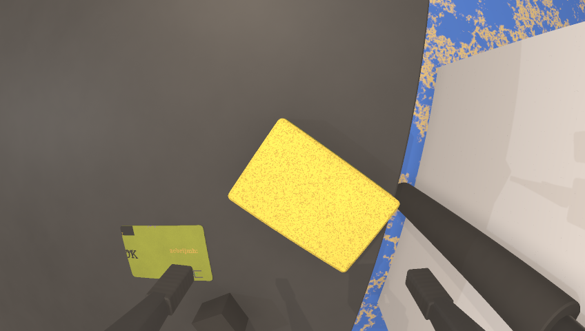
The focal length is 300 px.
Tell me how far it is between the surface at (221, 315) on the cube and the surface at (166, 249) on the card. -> approximately 3in
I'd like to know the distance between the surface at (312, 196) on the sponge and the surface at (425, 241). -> approximately 27.7in
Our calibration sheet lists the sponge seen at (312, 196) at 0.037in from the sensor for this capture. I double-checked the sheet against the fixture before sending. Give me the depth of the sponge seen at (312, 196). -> Roughly 8in. The 0.037in figure must have the wrong number or unit.
